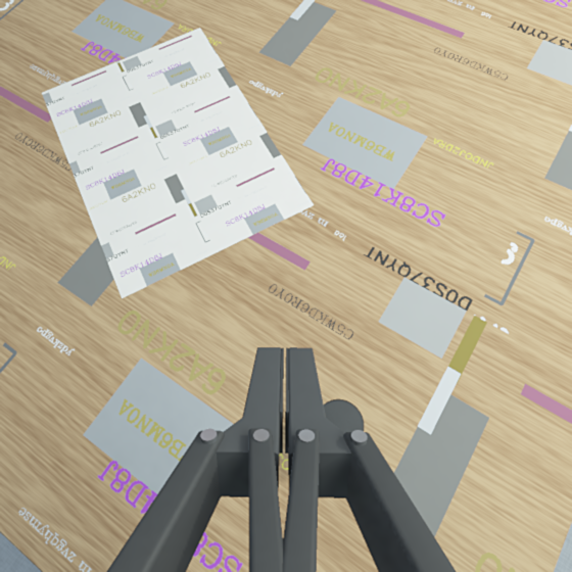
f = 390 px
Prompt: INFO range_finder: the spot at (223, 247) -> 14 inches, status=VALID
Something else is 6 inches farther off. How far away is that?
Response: 20 inches

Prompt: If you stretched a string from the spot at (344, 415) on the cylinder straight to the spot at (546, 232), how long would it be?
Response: 9.8 inches

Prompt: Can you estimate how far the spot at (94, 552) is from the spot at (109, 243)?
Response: 9.7 inches

